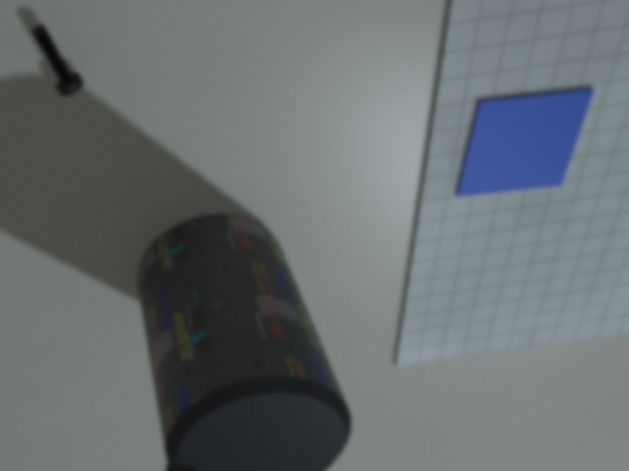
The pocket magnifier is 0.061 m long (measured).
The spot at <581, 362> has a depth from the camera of 0.511 m.
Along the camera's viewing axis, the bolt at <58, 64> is 0.285 m out.
